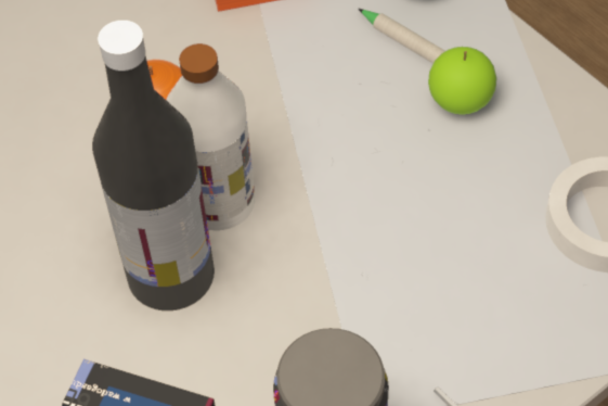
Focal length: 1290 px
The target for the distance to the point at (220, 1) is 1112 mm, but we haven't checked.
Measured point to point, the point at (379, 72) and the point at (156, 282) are 326 mm apart.
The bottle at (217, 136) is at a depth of 1034 mm.
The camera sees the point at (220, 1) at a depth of 1279 mm.
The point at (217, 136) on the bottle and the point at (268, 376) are 200 mm apart.
